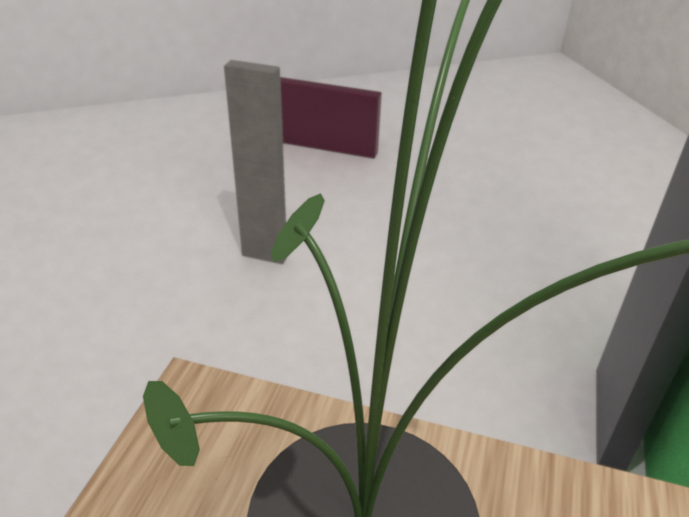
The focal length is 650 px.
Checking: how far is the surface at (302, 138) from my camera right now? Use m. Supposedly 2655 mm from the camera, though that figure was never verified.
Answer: Around 2.399 m
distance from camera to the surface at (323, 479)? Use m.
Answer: Around 0.341 m
